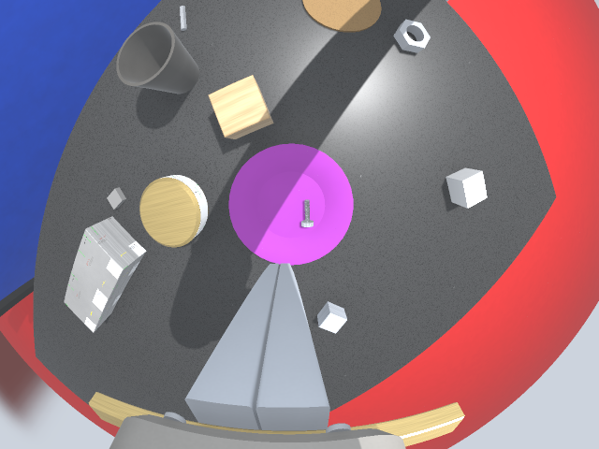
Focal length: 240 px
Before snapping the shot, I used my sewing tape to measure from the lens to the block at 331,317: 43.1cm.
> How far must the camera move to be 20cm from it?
23.1cm
